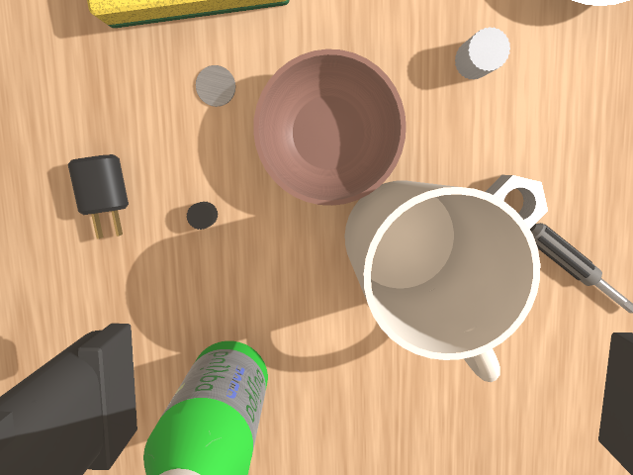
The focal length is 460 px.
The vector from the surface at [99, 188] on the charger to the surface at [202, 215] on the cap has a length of 6.3 cm.
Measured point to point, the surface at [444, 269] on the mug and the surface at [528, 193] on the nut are 7.1 cm apart.
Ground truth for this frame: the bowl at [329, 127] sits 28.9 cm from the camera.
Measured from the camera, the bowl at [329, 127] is 28.9 cm away.
